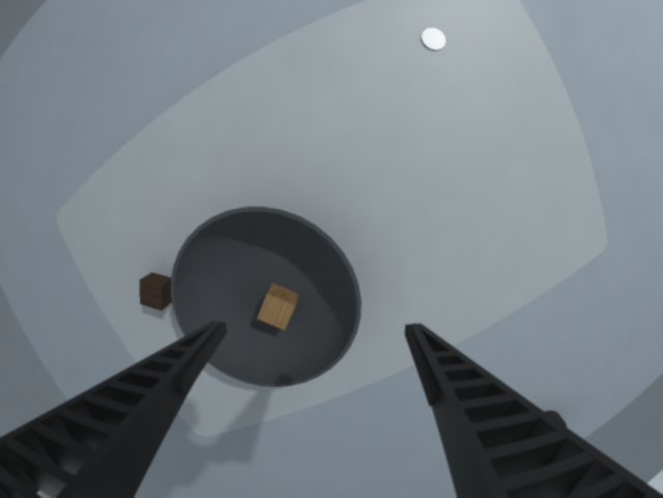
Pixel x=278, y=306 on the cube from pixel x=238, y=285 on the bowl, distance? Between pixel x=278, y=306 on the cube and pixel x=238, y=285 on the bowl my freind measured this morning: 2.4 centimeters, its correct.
I get 2.4 centimeters.
